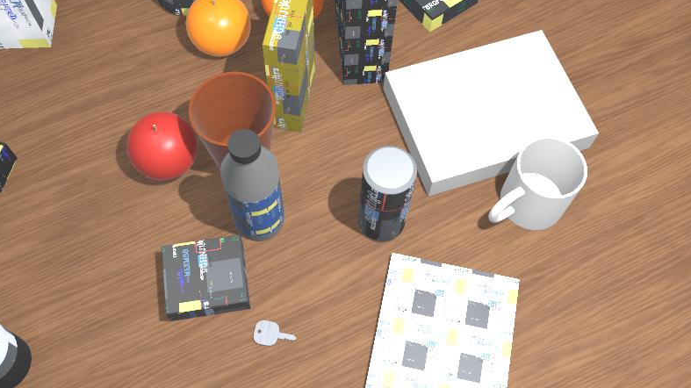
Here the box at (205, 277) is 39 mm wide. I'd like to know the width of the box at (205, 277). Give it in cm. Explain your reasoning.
True size ≈ 3.9 cm, as given
So the width is 3.9 cm.
